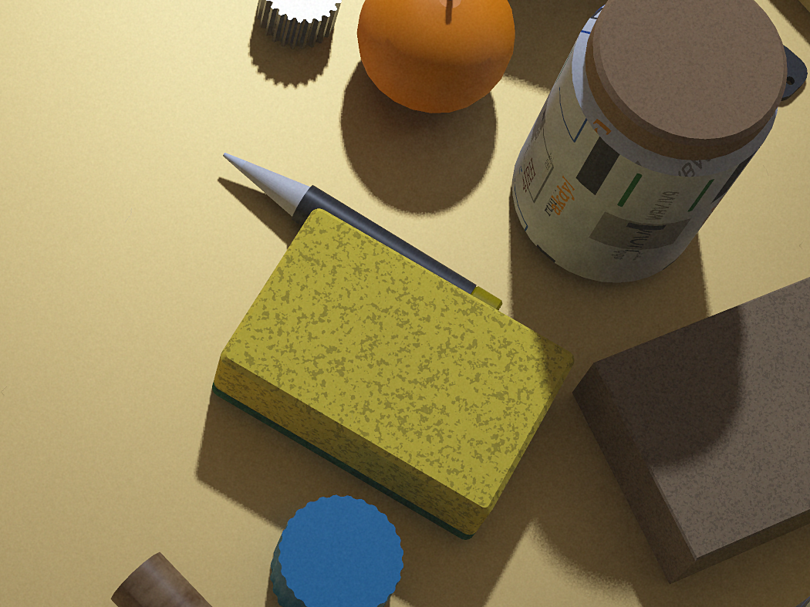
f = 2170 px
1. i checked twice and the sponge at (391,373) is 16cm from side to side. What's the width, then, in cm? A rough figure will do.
16cm
